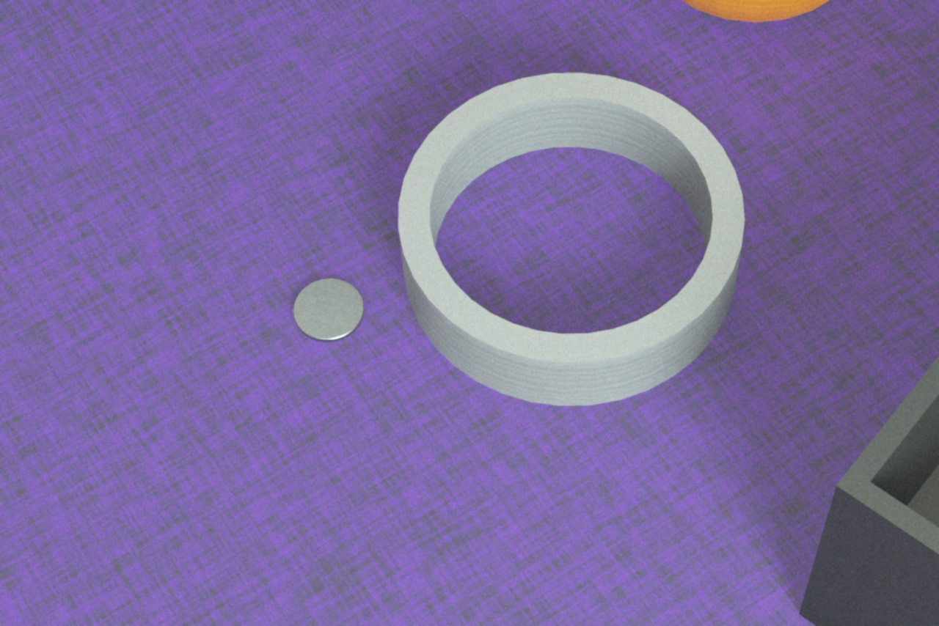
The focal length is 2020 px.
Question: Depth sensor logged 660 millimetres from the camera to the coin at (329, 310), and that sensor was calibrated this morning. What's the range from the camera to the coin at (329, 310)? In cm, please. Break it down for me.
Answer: Distance from the camera = 66.0 cm, as given
There's nothing to calculate: the depth is 66.0 cm.
